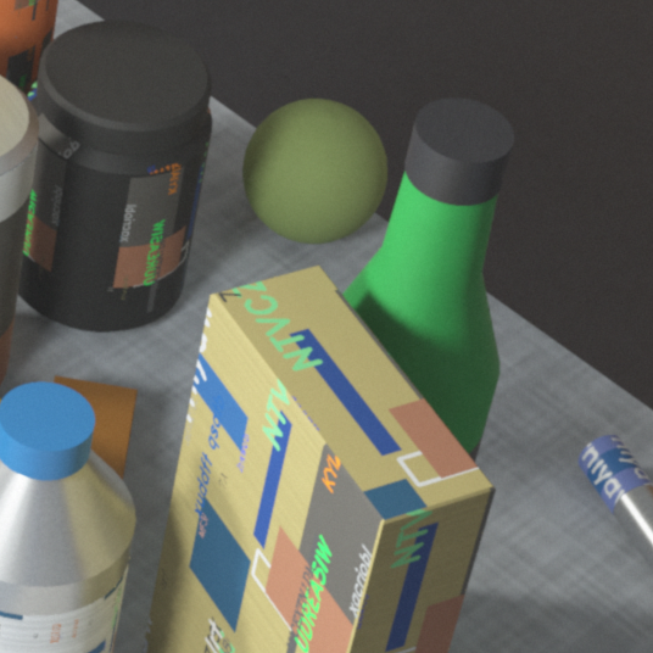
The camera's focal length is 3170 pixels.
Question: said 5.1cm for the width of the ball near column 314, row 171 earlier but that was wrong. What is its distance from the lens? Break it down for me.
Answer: Physical size ≈ 5.6 cm
Opposite edges: (243, 171), (386, 171)
Size in the image = 386 - 243 = 143 px
Distance = focal length * physical size / size in the image = 3170 * 5.6 / 143 = 124.1 cm
